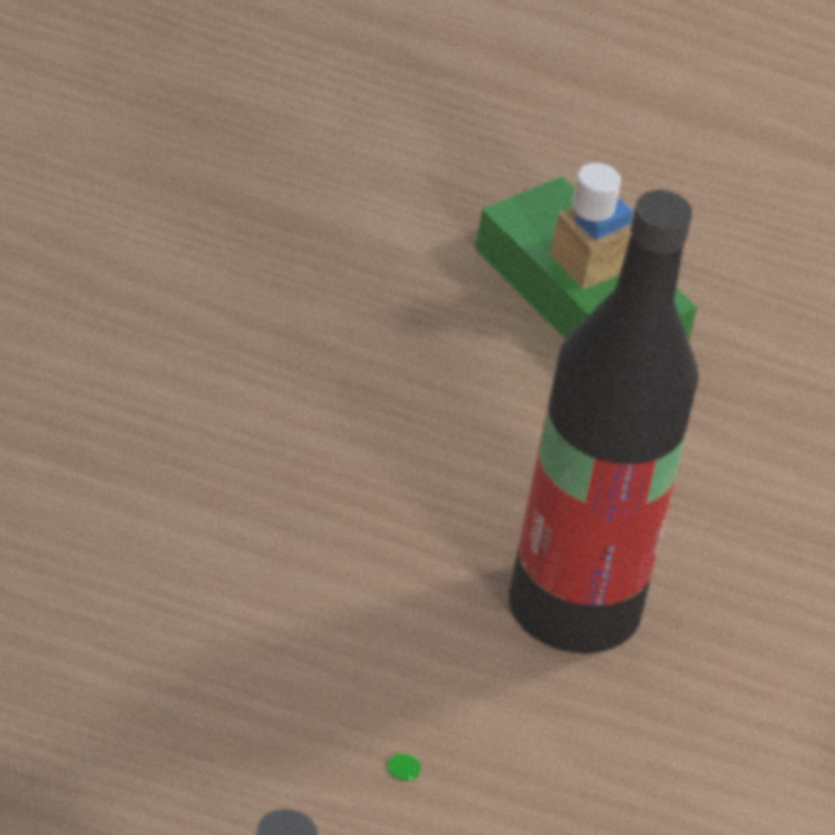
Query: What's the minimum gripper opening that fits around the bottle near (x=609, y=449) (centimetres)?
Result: roughly 7 cm
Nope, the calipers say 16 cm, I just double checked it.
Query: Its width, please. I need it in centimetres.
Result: 16 cm
